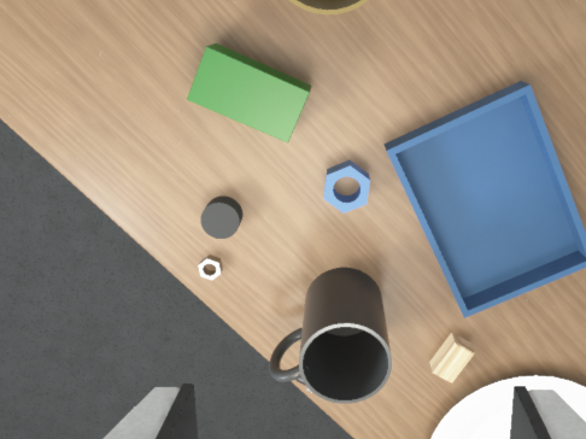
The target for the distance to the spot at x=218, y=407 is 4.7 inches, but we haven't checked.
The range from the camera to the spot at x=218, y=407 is 66.4 inches.
